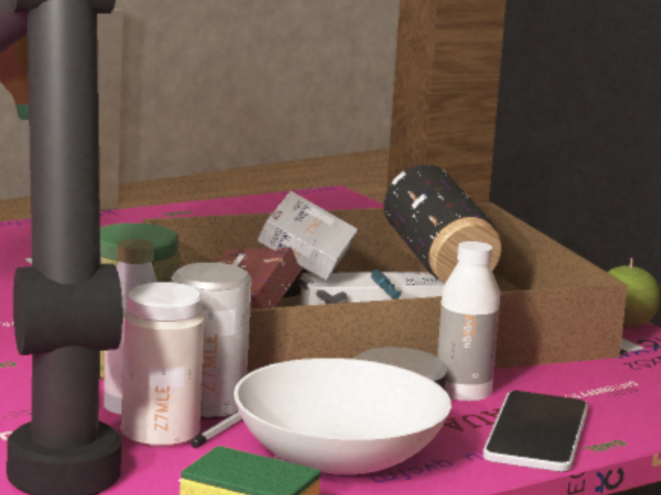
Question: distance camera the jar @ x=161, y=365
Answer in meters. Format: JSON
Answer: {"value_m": 1.37}

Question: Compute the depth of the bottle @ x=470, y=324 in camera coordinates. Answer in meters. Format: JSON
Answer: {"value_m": 1.51}

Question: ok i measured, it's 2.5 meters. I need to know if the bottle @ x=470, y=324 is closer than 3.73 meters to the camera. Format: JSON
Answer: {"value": true}

